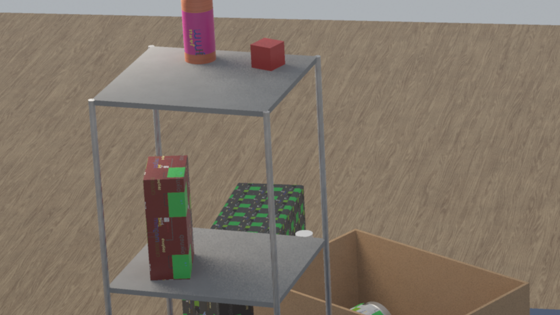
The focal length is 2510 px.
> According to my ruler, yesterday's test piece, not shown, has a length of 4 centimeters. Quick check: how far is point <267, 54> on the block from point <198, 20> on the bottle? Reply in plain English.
Roughly 12 centimeters in a straight line.
